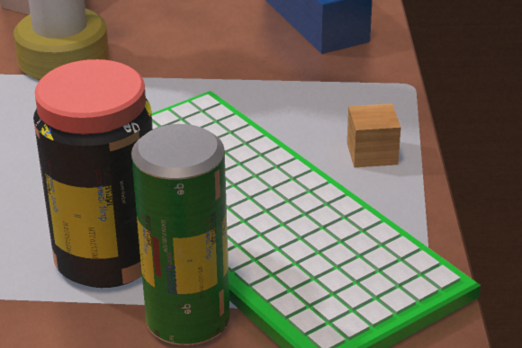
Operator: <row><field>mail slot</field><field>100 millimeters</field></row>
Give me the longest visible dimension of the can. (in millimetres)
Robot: Maybe 139 millimeters.
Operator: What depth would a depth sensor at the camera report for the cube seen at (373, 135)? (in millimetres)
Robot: The camera is 881 millimeters from the cube seen at (373, 135).
